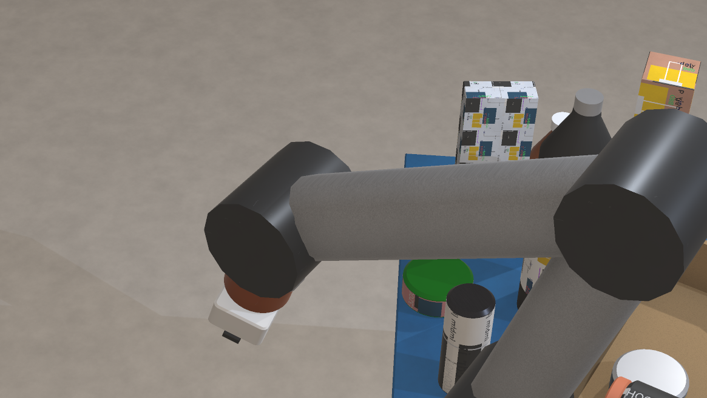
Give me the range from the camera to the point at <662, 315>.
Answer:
164.5 centimetres.
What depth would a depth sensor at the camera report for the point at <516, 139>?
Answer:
174.5 centimetres.
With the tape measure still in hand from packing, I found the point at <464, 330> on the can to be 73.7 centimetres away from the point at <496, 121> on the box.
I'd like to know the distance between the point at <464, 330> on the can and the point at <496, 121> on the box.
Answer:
73.7 centimetres.
